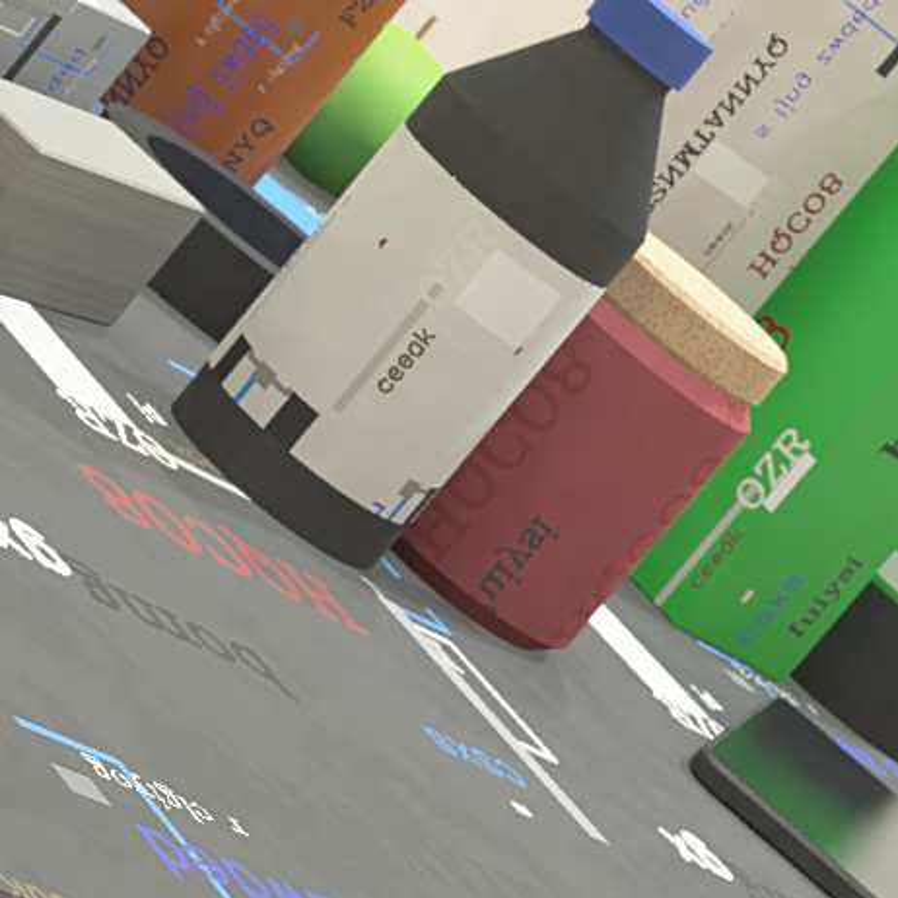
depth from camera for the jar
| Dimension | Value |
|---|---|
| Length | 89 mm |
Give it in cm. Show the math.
Actual span ≈ 8.9 cm (your figure)
Opposite edges: (466, 614), (727, 298)
Span in the image = sqrt((727 - 466)^2 + (614 - 298)^2) = 410 px
Focal length ≈ 4690 px
Distance from the camera = focal length * actual span / span in the image = 4690 * 8.9 / 410 = 101.8 cm
